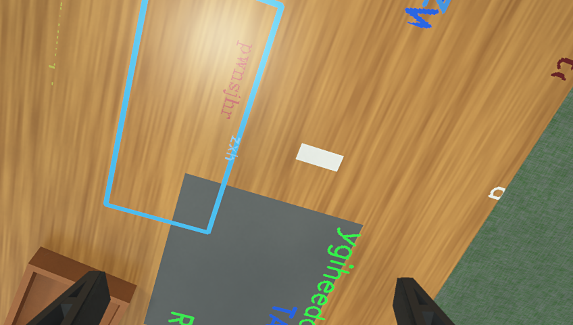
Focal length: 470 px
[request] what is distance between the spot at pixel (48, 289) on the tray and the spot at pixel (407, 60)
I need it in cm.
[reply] 28.8 cm
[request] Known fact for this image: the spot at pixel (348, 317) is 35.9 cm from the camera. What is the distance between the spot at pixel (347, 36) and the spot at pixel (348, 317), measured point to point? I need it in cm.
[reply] 21.4 cm
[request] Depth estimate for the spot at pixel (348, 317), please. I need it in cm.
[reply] 35.9 cm
